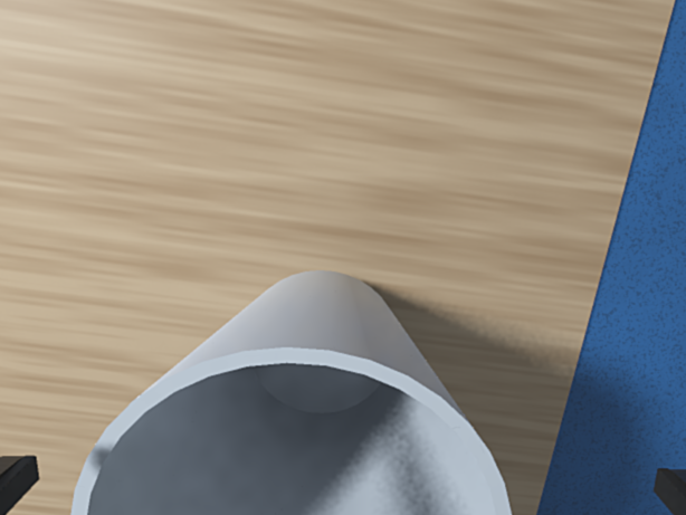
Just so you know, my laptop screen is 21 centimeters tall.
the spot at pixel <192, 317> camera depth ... 19.5 centimeters.
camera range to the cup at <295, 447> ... 18.1 centimeters.
